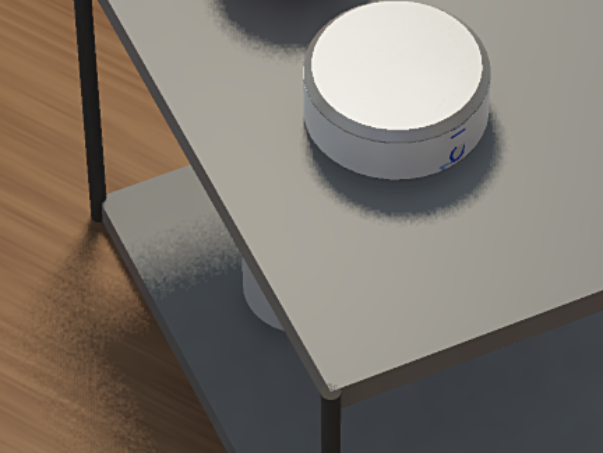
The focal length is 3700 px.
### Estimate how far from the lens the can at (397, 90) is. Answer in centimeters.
Somewhere near 166 centimeters.

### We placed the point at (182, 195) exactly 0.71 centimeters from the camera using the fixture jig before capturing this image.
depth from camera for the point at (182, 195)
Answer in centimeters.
That 0.71 centimeters doesn't fit this picture. I'd estimate 191 centimeters.

